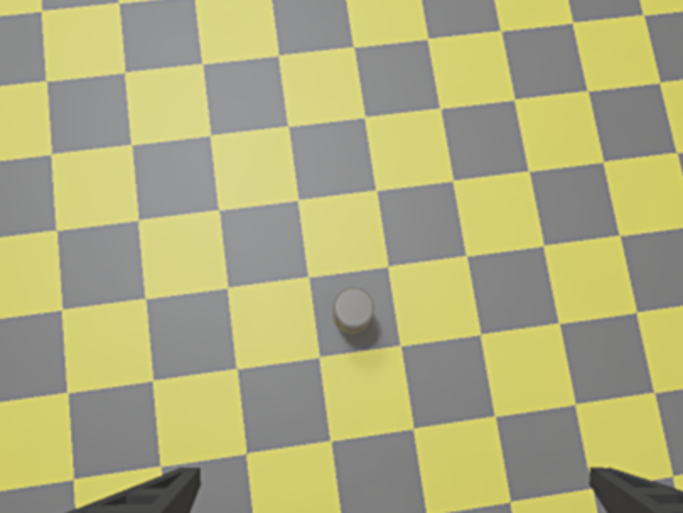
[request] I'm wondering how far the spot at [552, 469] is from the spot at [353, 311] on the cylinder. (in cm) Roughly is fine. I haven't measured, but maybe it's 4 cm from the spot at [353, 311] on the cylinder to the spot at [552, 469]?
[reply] 17
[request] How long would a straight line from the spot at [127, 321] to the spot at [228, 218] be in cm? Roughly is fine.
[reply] 10
